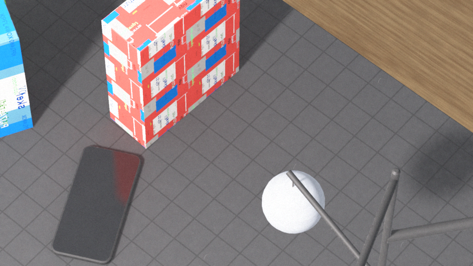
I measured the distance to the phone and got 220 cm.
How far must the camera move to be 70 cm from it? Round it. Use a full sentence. That would be 150 cm.
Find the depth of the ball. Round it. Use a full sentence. The range from the camera to the ball is 191 cm.
